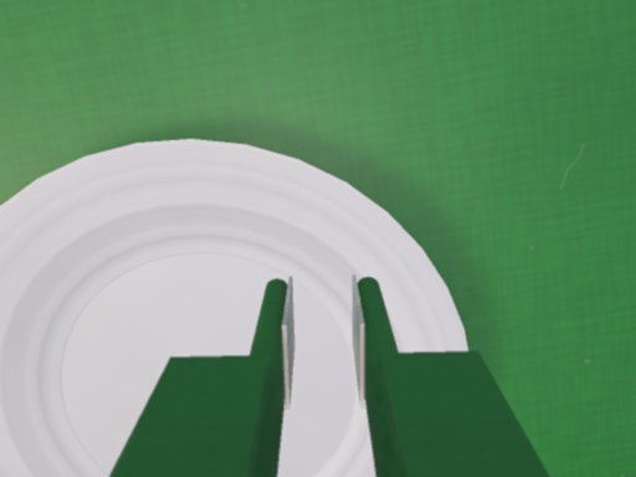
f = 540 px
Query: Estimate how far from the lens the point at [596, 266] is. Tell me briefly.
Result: Roughly 0.239 m from the viewpoint.
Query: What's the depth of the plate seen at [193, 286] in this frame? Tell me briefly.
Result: Somewhere near 0.232 m.
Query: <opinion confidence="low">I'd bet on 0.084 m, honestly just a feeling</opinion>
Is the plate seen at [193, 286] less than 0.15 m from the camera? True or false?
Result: False.
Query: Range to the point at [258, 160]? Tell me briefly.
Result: The point at [258, 160] sits about 0.203 m away.
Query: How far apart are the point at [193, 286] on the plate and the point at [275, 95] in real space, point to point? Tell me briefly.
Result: Straight line: 0.088 m.
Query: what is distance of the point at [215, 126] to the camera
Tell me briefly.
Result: Approximately 0.218 m.
